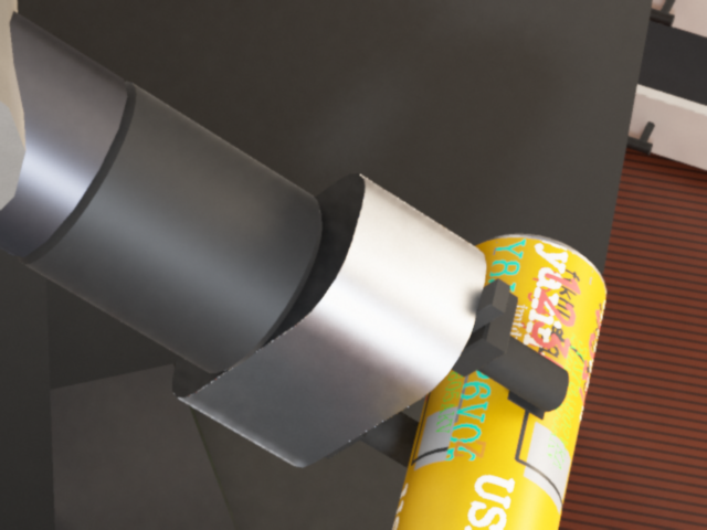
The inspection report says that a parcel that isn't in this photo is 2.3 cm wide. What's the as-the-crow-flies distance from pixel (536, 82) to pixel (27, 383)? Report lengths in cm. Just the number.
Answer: 25
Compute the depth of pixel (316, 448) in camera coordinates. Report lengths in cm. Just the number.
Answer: 92.3
